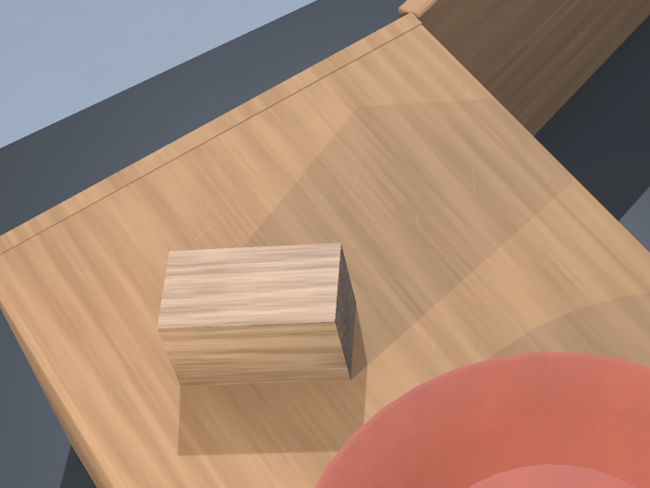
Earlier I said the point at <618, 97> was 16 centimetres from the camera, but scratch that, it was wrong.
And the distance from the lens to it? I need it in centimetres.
105.8 centimetres
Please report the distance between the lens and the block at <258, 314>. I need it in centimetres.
72.5 centimetres
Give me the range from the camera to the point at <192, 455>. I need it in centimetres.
73.9 centimetres
